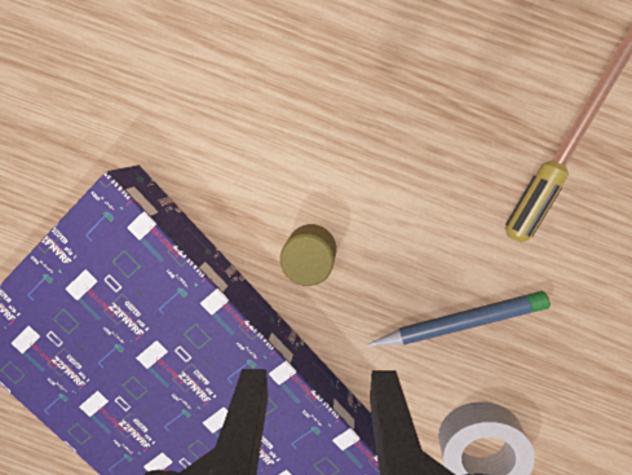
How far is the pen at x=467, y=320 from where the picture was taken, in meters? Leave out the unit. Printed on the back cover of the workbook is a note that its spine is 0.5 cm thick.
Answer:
0.239
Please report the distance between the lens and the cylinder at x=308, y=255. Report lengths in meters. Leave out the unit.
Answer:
0.223
